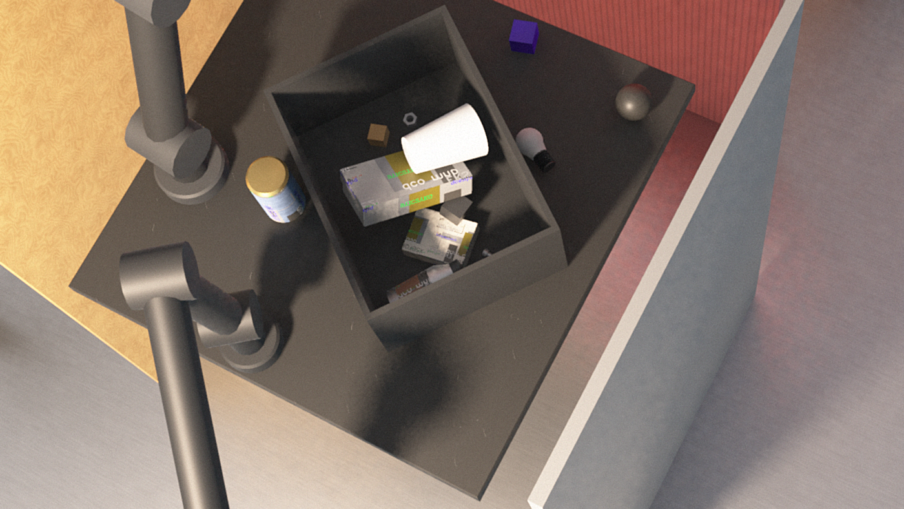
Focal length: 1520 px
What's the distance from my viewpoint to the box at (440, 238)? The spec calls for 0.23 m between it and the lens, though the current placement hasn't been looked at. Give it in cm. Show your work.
Actual size ≈ 7.1 cm
Opposite edges: (433, 263), (446, 219)
Size in the image = √((446 - 433)² + (263 - 219)²) = 46 px
Depth = focal length · actual size / size in the image = 1520 · 7.1 / 46 = 234.6 cm
